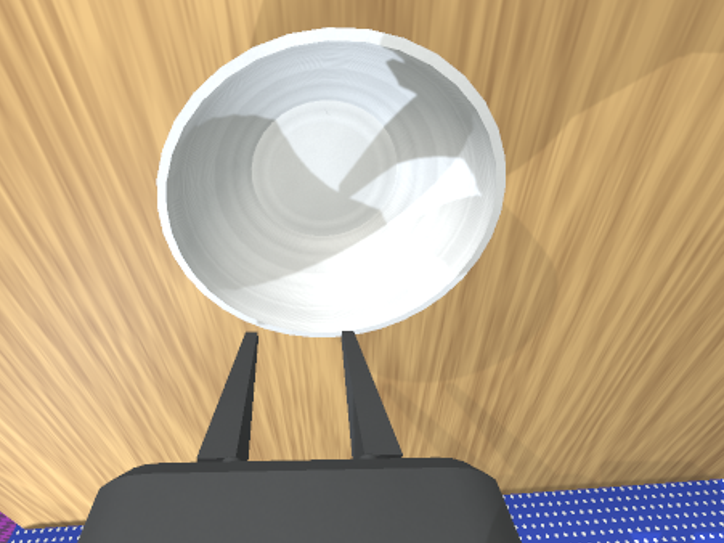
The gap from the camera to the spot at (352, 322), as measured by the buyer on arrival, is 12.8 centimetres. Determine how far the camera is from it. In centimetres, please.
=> 12.8
